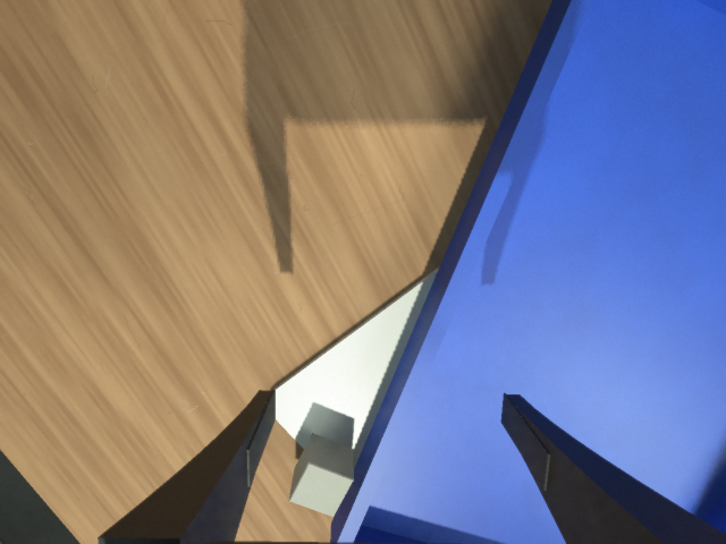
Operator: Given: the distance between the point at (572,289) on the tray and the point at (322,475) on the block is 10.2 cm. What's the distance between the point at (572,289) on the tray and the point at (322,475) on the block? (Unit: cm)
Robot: 10.2 cm
